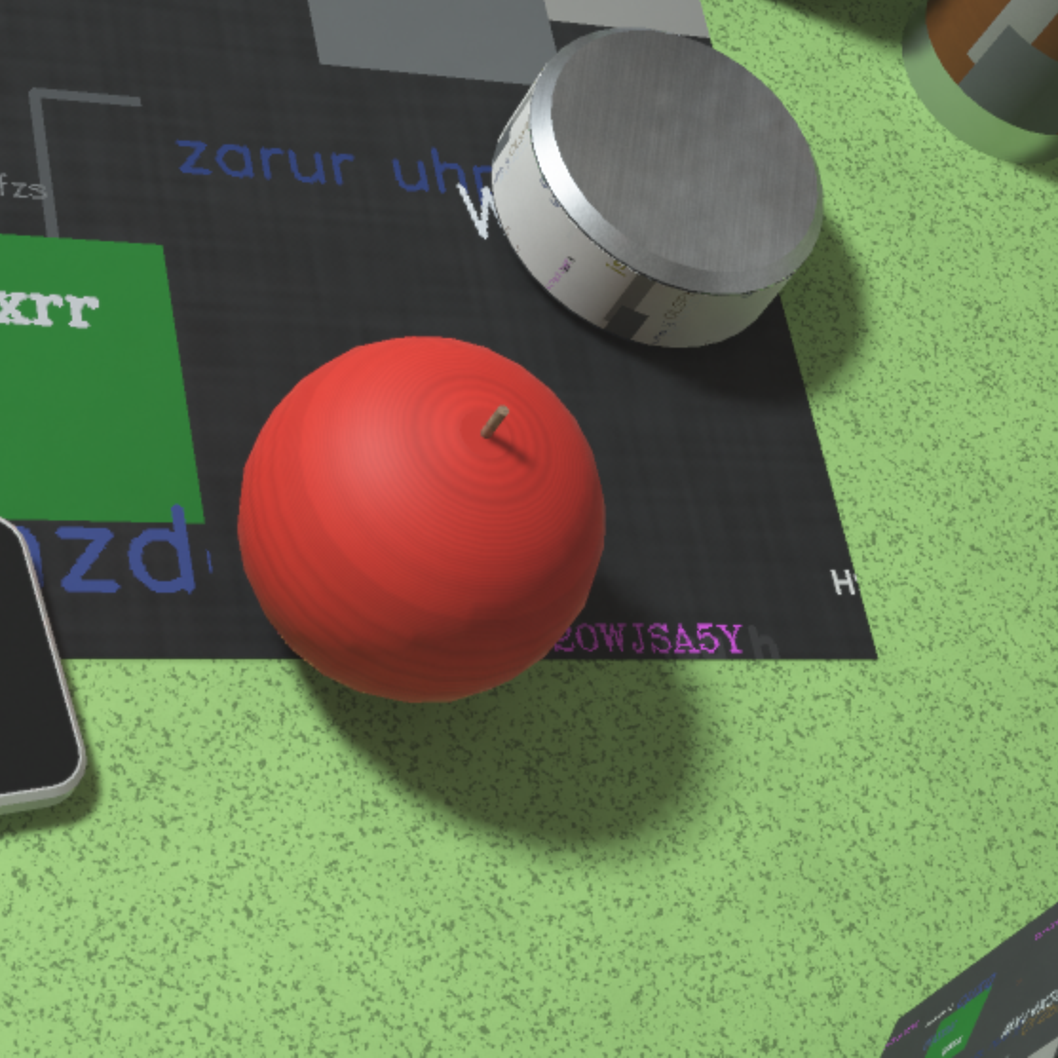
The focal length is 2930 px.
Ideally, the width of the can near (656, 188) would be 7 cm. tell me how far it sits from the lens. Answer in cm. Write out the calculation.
Real span ≈ 8.3 cm
Opposite edges: (530, 87), (780, 288)
Apparent span = √((780 − 530)² + (288 − 87)²) = 321 px
Distance = focal length × real span / apparent span = 2930 × 8.3 / 321 = 75.8 cm
